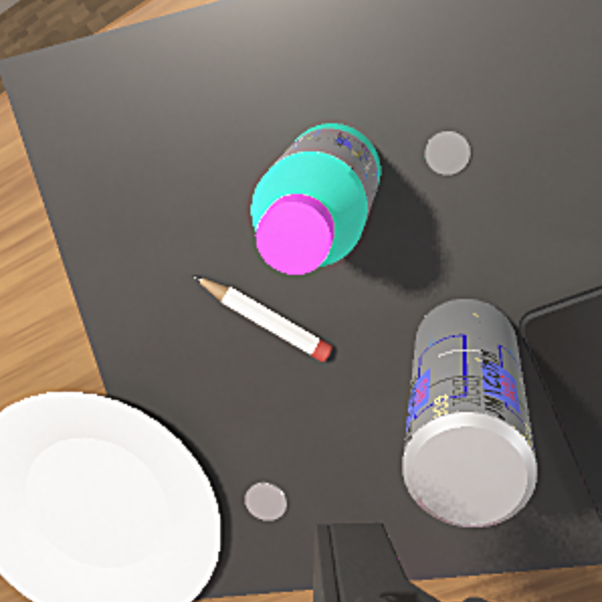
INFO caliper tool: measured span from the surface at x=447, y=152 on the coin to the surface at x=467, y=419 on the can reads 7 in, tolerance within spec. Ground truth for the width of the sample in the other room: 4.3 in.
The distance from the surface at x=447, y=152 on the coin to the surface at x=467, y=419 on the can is 7 in.
